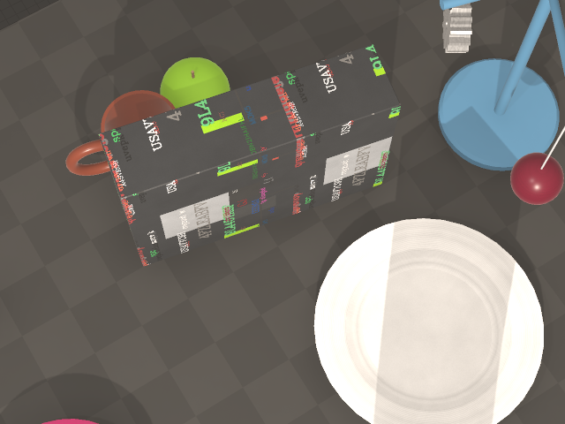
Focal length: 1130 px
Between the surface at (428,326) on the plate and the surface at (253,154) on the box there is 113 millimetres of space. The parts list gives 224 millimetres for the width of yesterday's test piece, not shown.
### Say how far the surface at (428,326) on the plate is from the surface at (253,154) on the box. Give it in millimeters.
I get 113 millimetres.

